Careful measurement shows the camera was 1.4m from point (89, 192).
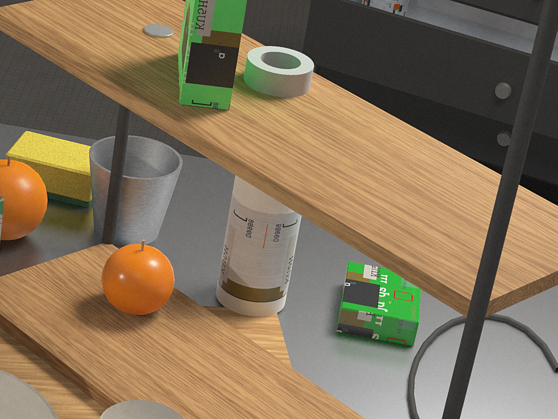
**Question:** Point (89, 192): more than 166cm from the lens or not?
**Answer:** nope

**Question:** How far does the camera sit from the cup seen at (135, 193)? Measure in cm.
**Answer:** 133cm.

